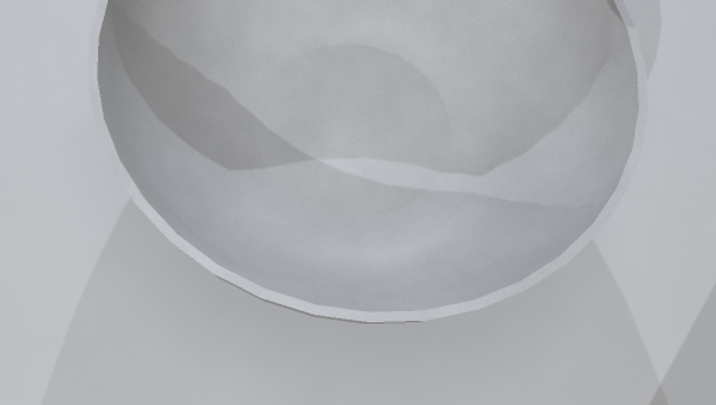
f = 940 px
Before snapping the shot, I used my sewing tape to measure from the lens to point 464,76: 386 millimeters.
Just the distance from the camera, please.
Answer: 386 millimeters
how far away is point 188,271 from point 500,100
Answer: 140 millimeters
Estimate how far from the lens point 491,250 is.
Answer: 339 millimeters
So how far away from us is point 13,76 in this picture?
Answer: 369 millimeters
